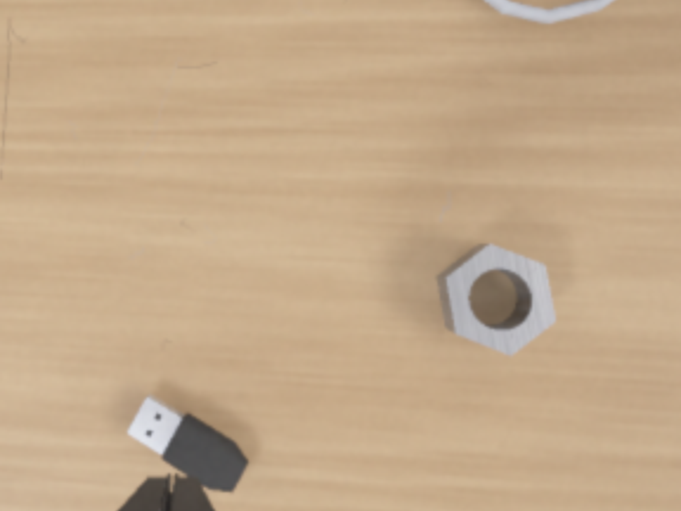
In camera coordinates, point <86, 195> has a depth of 0.207 m.
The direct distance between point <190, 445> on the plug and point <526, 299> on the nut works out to 0.101 m.
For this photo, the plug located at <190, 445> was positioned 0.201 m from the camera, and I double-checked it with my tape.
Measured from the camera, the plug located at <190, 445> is 0.201 m away.
